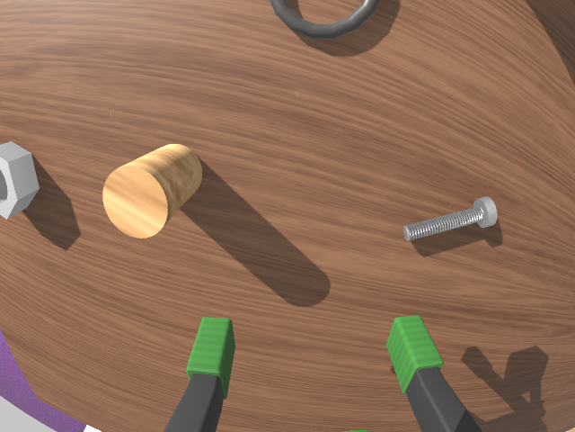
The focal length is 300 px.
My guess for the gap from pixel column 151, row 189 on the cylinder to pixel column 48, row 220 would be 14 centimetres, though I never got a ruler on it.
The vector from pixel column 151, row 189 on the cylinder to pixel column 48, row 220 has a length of 11.9 centimetres.
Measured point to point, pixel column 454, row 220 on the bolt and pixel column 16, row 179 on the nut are 23.4 centimetres apart.
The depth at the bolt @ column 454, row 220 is 12.9 centimetres.
